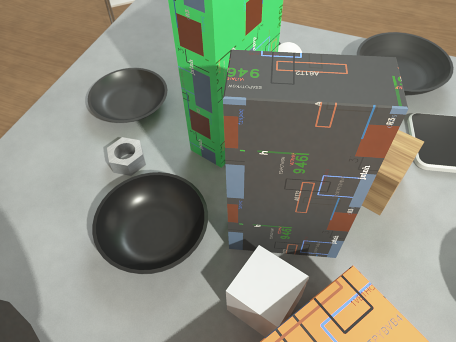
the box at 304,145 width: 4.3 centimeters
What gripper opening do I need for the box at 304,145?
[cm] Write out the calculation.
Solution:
Actual span ≈ 4.3 cm (given)
There's nothing to calculate: the width is 4.3 cm.
